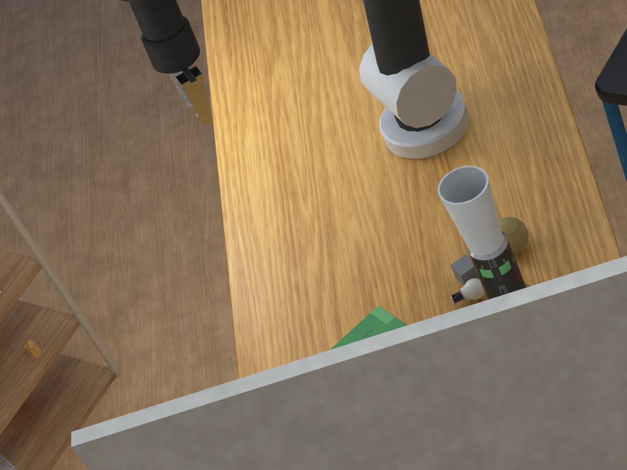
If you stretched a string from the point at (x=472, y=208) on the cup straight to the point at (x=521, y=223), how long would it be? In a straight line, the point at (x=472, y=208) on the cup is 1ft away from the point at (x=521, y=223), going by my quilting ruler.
No need to estimate: it's 1ft.
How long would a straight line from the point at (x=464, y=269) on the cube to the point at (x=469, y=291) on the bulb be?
Straight line: 0.1ft.
